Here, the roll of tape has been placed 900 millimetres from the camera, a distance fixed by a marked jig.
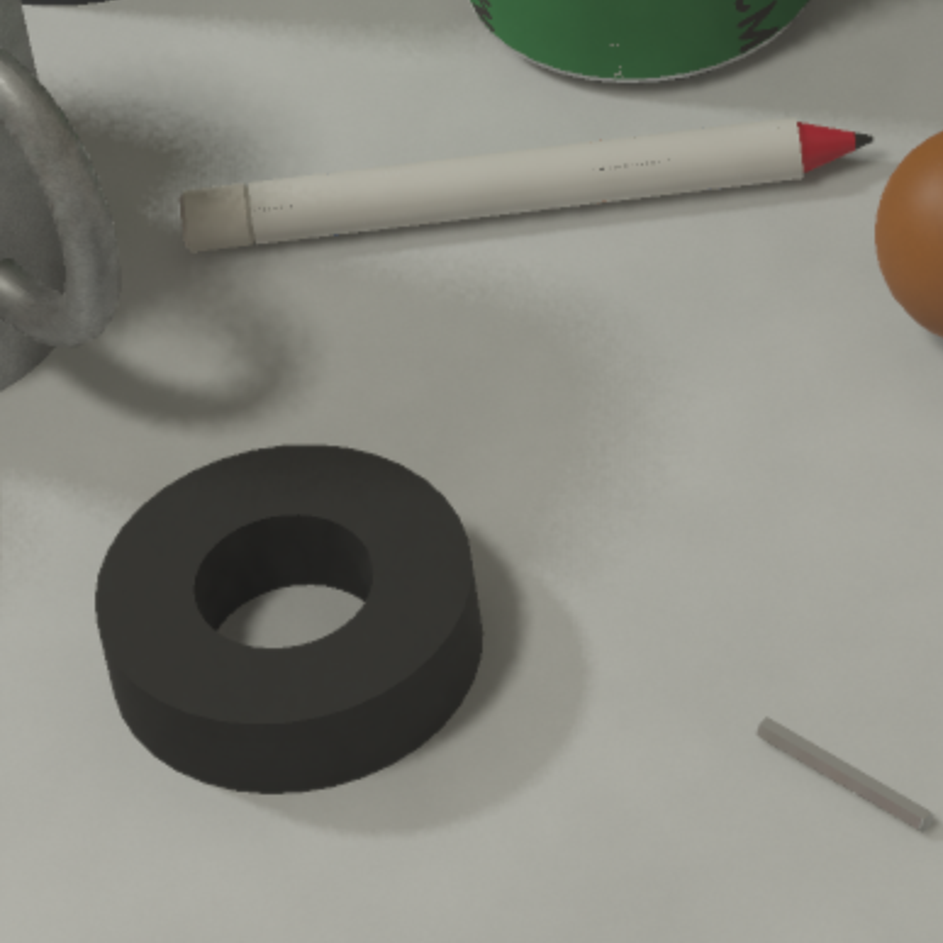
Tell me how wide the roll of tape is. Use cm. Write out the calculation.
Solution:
Depth ≈ 90.0 cm (as stated)
Opposite edges: (104, 650), (476, 588)
Size in the image = sqrt((476 - 104)^2 + (650 - 588)^2) = 377 px
Focal length ≈ 5090 px
Actual size = depth * size in the image / focal length = 90.0 * 377 / 5090 = 6.7 cm
